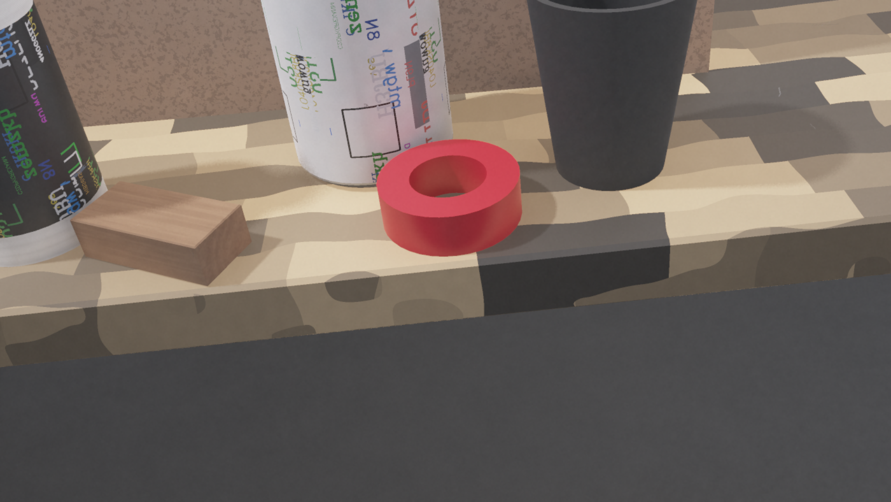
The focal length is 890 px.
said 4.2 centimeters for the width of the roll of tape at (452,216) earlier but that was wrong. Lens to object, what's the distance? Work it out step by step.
Physical span ≈ 5.6 cm
Edges: (380, 209), (520, 186)
Span in pixels = sqrt((520 - 380)^2 + (209 - 186)^2) = 142 px
Depth = focal length * physical span / span in pixels = 890 * 5.6 / 142 = 35.1 cm
